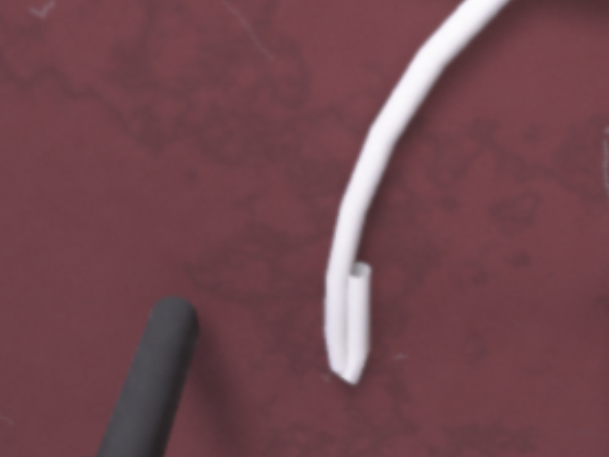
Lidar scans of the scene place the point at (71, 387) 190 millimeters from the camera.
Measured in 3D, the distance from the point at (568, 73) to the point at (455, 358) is 76 millimeters.
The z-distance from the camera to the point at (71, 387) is 190 millimeters.
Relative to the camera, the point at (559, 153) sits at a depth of 144 millimeters.
